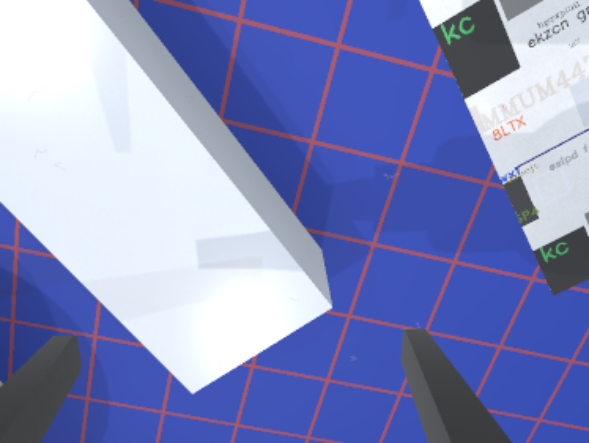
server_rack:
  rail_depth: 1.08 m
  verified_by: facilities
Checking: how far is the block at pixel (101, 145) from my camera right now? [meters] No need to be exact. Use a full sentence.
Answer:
Relative to the camera, the block at pixel (101, 145) sits at a depth of 0.13 m.
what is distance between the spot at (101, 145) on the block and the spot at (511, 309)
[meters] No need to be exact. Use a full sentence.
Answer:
The vector from the spot at (101, 145) on the block to the spot at (511, 309) has a length of 0.15 m.
